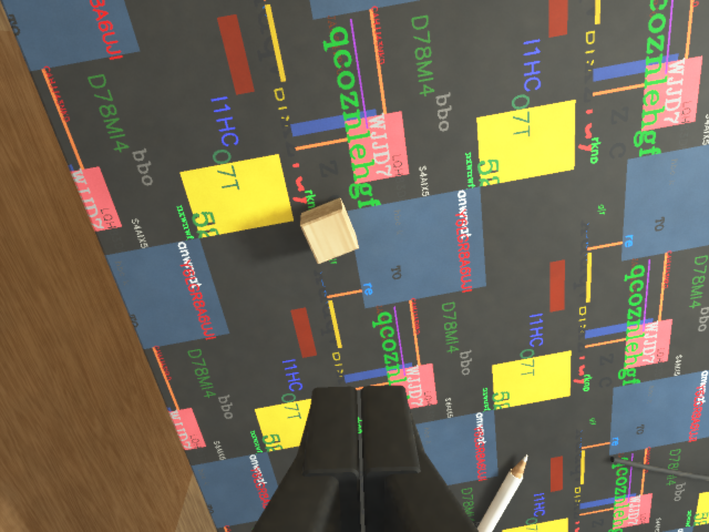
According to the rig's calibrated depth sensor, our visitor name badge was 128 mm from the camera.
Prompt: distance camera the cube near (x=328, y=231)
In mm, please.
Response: ~258 mm.

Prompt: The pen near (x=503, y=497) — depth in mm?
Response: ~368 mm.

